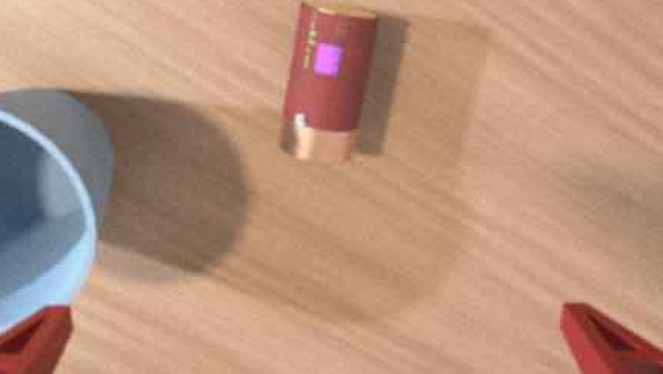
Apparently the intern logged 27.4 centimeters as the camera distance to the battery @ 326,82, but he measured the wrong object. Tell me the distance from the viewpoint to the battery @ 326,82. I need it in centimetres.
30.5

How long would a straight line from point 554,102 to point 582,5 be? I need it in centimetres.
4.3

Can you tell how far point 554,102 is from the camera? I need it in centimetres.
34.3

